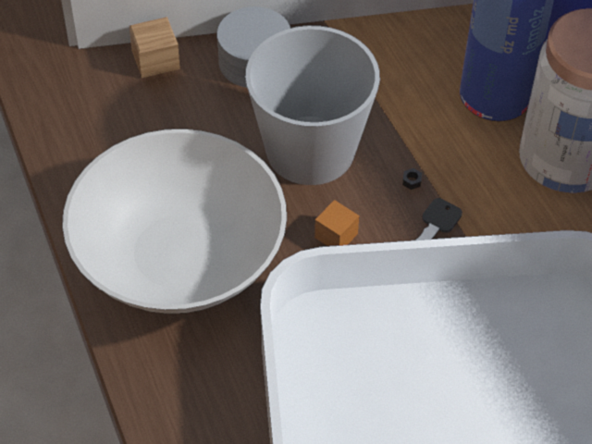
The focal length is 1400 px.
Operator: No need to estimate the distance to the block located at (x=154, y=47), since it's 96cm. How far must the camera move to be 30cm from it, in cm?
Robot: 66cm.
